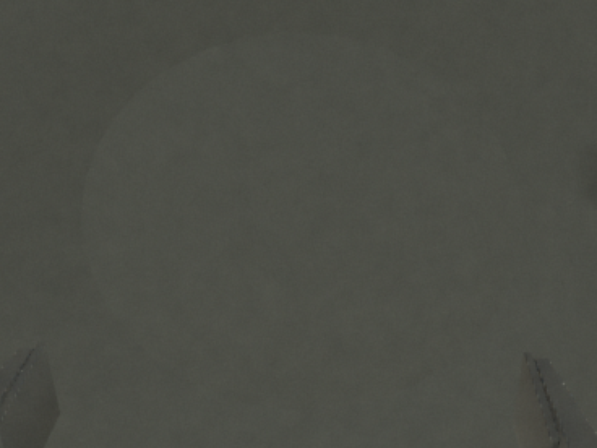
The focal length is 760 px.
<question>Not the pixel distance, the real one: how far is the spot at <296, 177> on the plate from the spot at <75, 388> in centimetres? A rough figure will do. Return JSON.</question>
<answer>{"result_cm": 10}</answer>
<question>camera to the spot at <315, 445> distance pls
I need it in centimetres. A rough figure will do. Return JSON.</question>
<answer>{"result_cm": 24}</answer>
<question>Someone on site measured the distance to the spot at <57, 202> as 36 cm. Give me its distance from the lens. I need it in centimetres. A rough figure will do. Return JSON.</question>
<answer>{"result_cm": 36}</answer>
